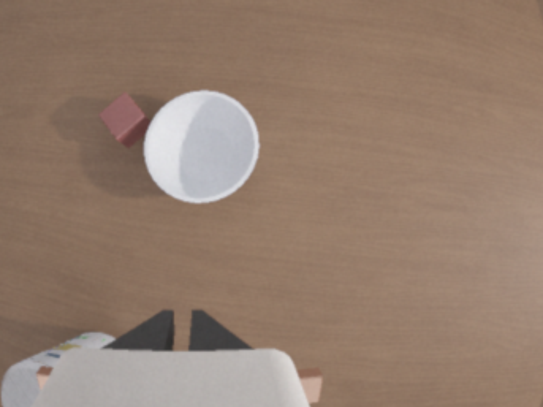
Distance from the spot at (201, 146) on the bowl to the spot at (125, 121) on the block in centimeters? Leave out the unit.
7
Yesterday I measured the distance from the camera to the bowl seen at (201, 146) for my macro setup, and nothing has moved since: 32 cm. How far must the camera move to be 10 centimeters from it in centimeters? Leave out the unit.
22
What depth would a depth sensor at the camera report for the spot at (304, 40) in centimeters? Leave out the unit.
33.8
